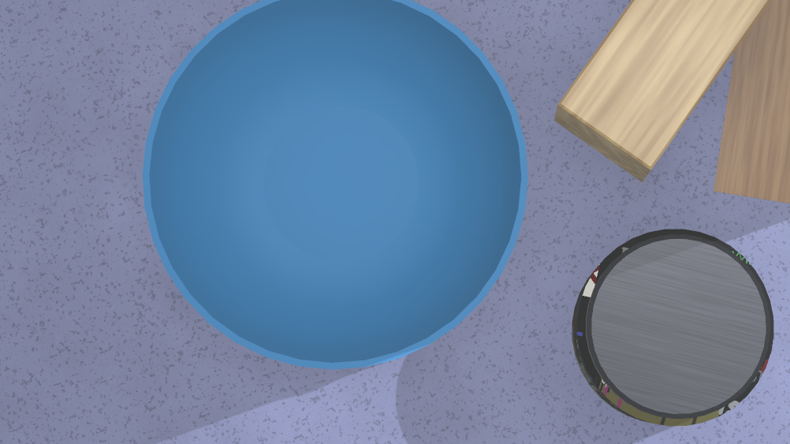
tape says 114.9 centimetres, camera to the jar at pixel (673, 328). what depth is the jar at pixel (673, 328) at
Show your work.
Depth ≈ 114.9 cm (from the question)
Answer: 114.9 cm
